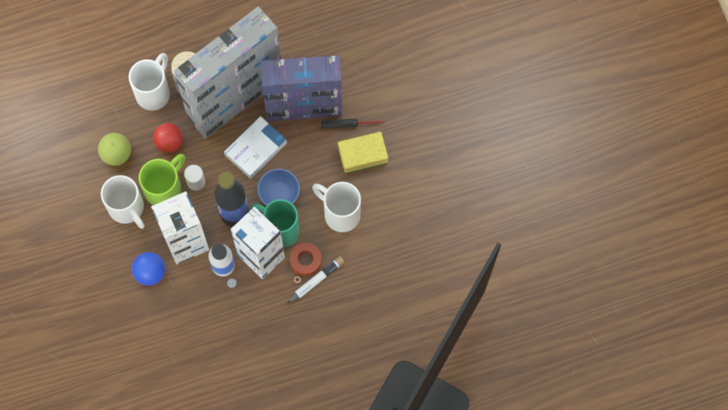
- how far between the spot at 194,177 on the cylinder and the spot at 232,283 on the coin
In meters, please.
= 0.23
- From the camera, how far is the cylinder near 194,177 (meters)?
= 3.2
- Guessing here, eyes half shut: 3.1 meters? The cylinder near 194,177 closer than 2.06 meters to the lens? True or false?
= false
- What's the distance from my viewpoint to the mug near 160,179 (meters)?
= 3.25
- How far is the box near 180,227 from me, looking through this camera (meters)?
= 3.01
